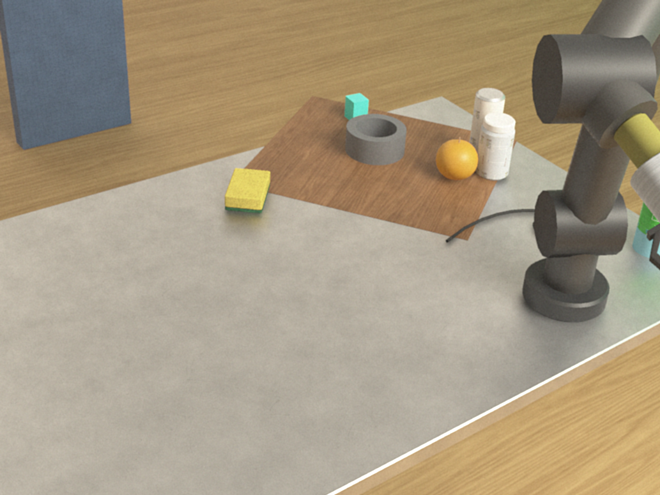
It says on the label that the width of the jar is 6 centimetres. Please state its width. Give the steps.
Physical size = 6.0 cm (your figure)
No estimate is needed, so the answer is 6.0 cm.
